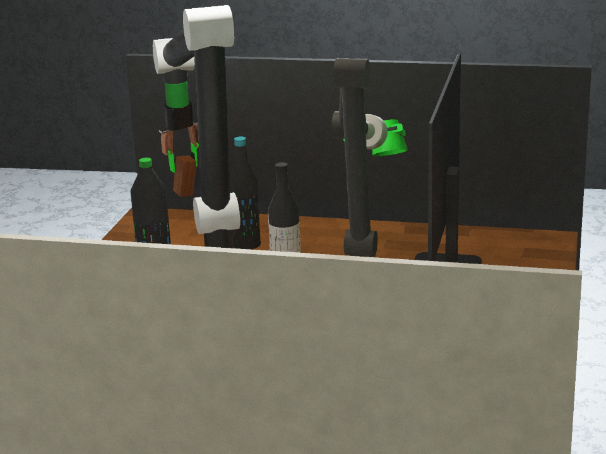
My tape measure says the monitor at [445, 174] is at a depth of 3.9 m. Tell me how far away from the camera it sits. 3.9 m
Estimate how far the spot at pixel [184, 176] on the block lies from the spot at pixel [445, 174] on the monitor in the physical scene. approx. 1.18 m
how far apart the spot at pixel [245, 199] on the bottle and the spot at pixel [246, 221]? approx. 0.09 m
